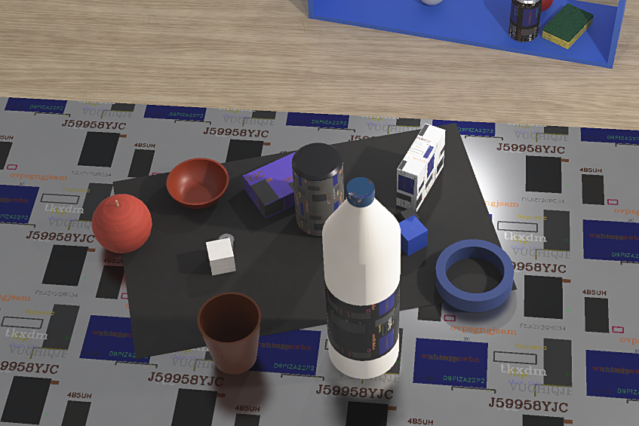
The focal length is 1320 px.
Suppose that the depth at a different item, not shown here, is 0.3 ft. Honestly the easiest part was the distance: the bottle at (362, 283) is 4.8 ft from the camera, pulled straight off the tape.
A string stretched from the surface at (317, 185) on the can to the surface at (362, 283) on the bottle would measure 0.8 ft.
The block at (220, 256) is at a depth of 5.6 ft.
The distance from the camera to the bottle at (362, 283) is 4.8 ft.
